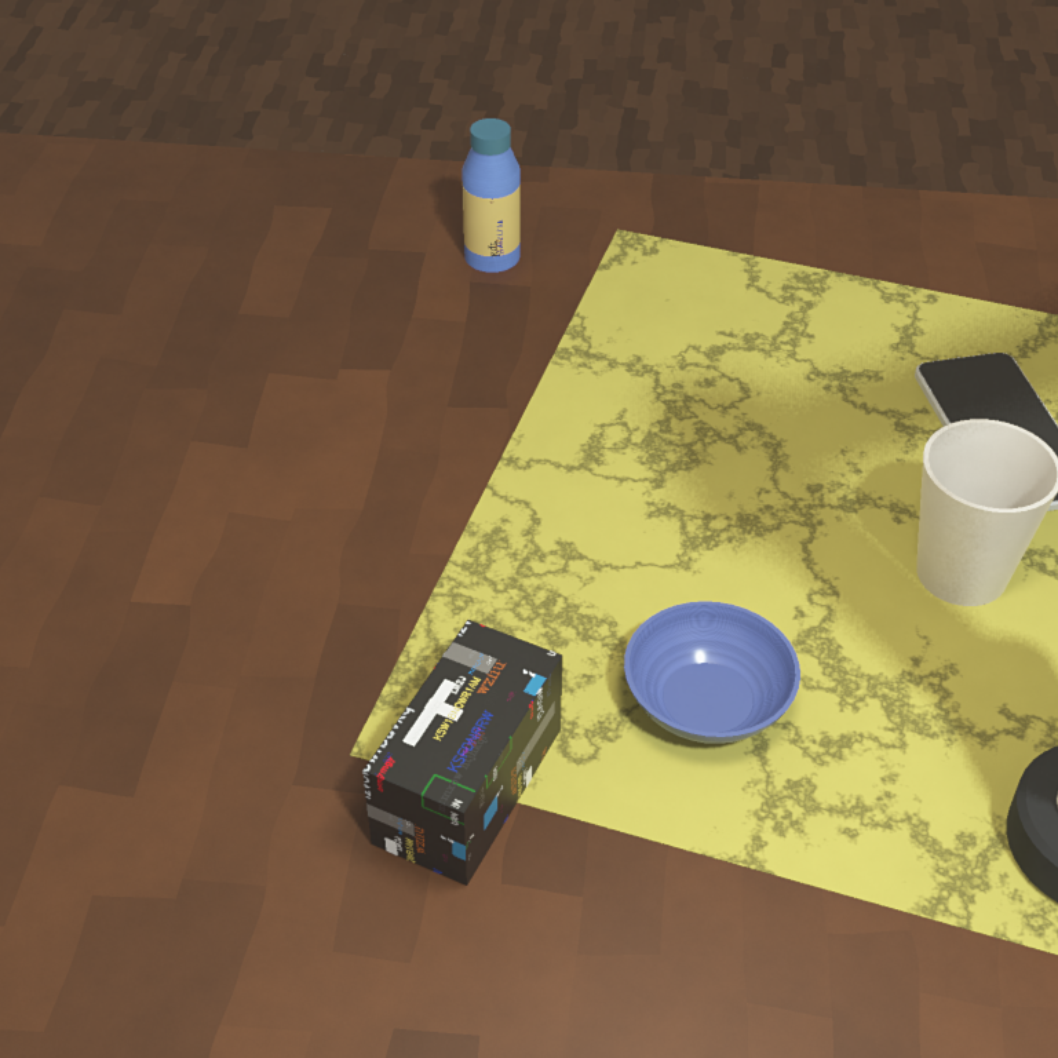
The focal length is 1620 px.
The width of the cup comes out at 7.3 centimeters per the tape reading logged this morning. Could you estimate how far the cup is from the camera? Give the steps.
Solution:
Real size ≈ 7.3 cm (given)
Edge pixels: (921, 484), (1031, 538)
Apparent size = √((1031 - 921)² + (538 - 484)²) = 123 px
Distance from the camera = focal length × real size / apparent size = 1620 × 7.3 / 123 = 96.1 cm
